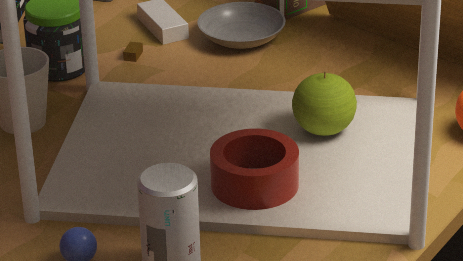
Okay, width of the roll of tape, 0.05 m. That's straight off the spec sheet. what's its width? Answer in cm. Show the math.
True span ≈ 5.0 cm, as given
No estimate is needed, so the answer is 5.0 cm.
